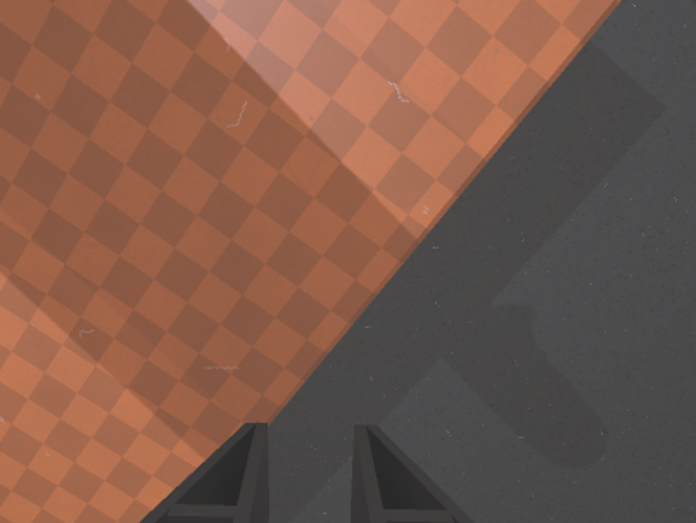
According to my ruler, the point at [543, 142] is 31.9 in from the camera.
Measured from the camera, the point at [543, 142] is 31.9 in away.
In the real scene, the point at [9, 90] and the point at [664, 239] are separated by 37.2 in, point to point.
